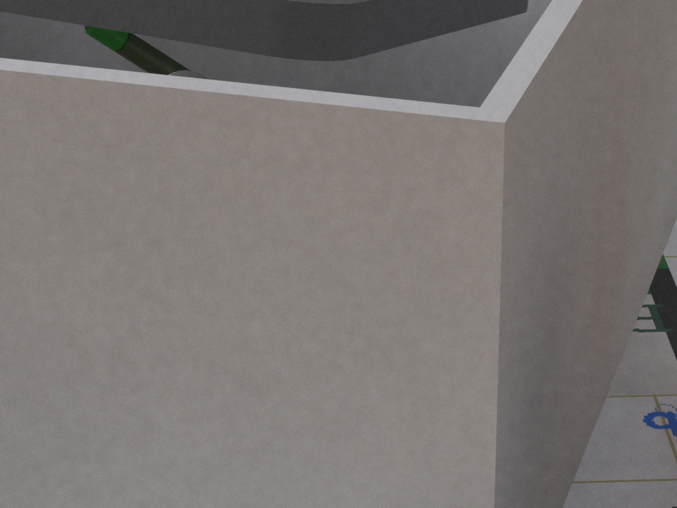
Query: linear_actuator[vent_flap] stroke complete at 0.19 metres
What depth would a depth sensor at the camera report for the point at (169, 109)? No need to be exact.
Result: 0.54 metres.
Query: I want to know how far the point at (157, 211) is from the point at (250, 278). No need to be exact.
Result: 0.03 metres.
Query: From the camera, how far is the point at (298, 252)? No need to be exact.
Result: 0.54 metres.
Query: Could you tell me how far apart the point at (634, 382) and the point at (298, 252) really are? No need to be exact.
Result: 0.24 metres.
